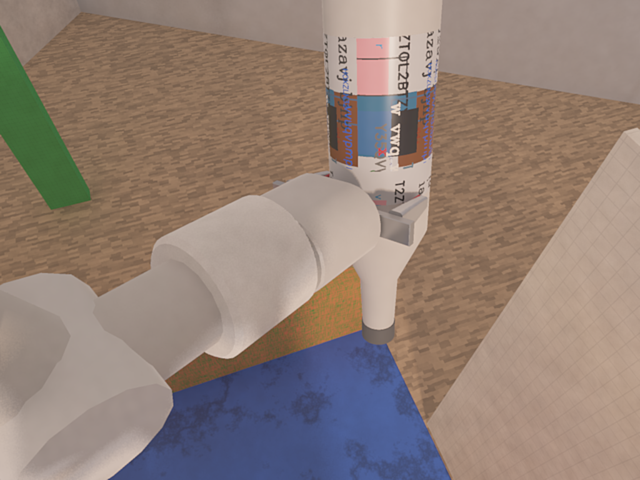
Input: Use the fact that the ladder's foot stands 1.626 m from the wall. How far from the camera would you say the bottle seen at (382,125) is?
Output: approximately 0.311 m
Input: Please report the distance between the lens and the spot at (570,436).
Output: approximately 0.836 m
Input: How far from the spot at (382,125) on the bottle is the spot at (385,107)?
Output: approximately 0.012 m
